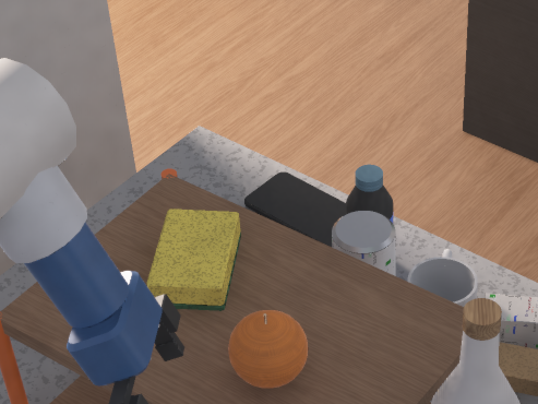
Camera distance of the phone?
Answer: Around 1.59 m.
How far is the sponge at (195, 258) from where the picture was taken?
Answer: About 1.24 m from the camera.
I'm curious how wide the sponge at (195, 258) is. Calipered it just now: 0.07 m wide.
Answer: According to the information above, 0.07 m.
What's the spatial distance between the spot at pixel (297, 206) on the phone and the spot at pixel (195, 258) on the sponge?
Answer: It comes to 0.34 m.
